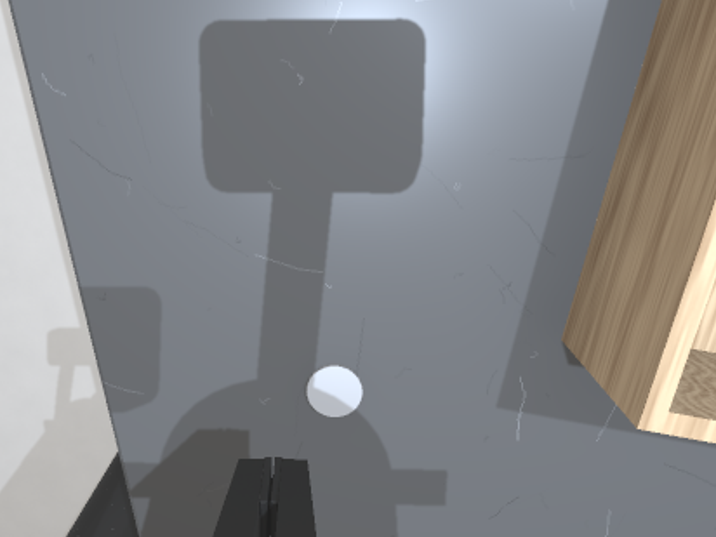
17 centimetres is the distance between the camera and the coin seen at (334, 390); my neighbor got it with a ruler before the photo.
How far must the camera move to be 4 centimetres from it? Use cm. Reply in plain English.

It works out to 13 centimetres.

